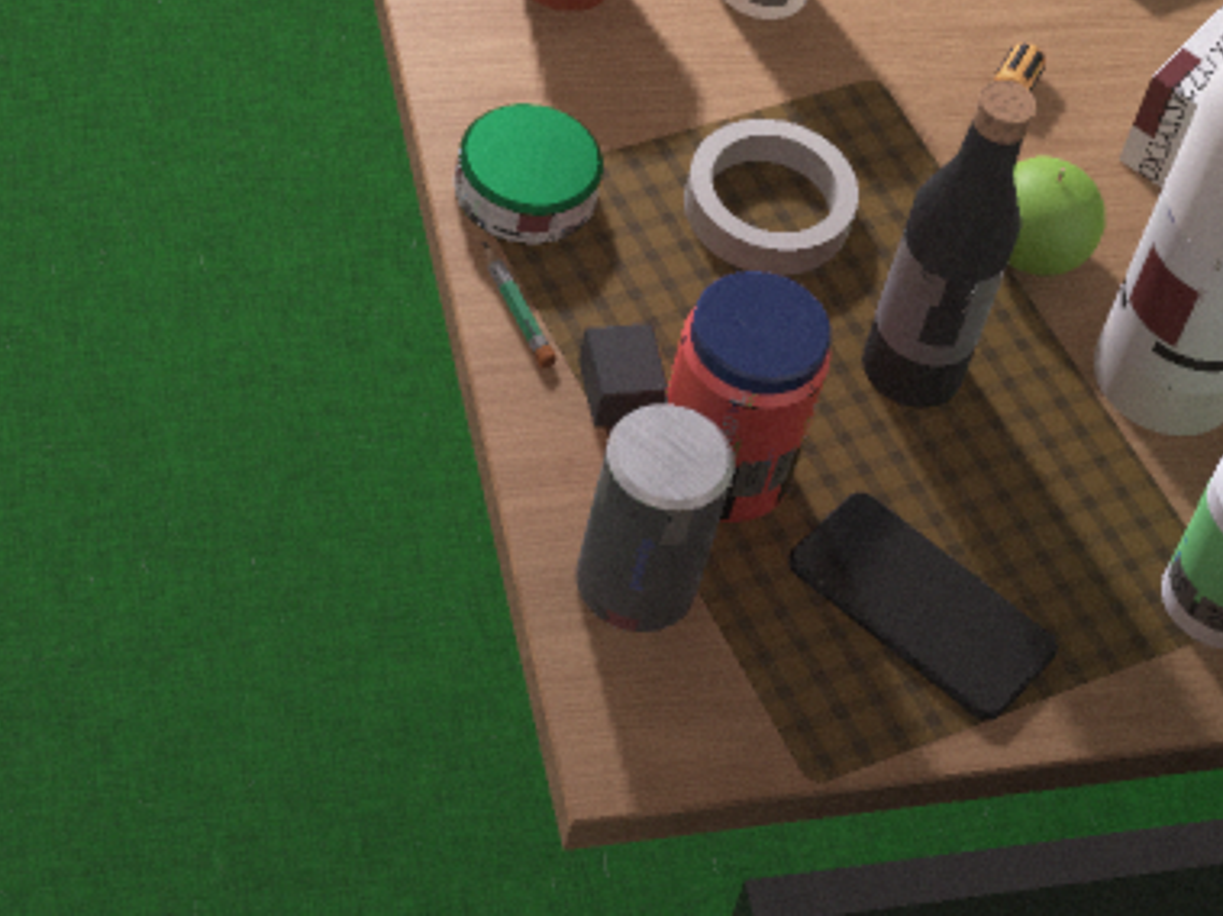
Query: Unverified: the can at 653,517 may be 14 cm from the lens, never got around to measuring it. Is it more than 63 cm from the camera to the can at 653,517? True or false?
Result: true
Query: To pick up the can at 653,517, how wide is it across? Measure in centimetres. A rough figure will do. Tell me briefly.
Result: It's about 6 cm across.
